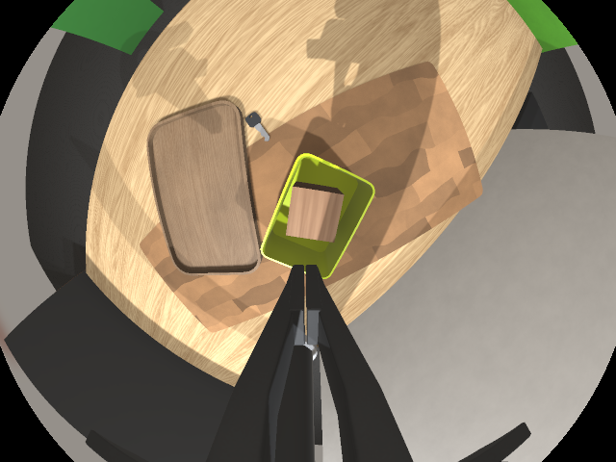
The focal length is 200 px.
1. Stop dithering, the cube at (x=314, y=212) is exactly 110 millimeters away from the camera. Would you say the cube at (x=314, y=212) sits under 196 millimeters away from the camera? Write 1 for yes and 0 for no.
1
